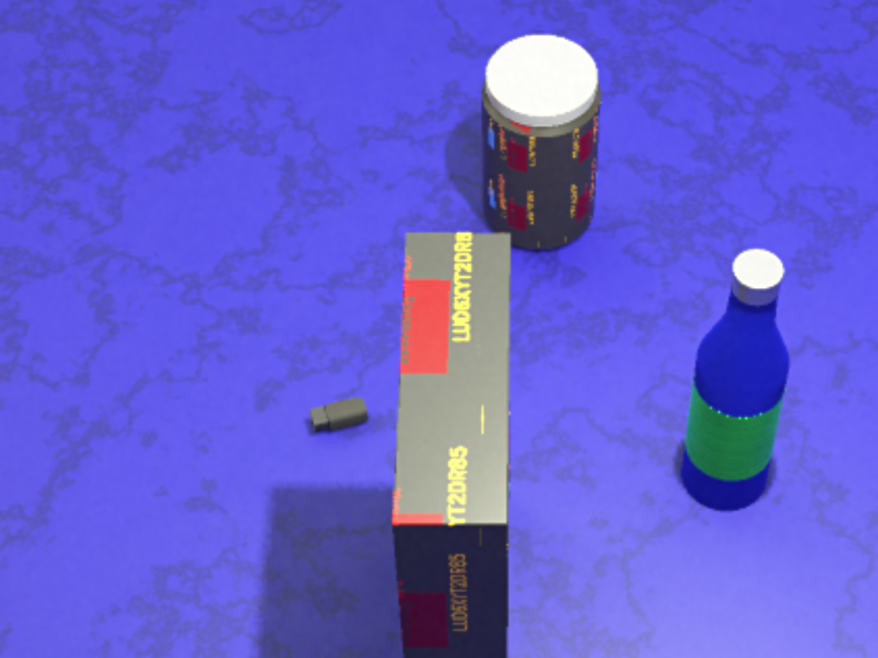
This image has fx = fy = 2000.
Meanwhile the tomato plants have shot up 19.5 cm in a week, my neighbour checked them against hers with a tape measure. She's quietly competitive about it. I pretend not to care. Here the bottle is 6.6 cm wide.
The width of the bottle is 6.6 cm.
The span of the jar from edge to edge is 9.3 cm.
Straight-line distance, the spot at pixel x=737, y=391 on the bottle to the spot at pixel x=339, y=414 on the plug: 34 cm.
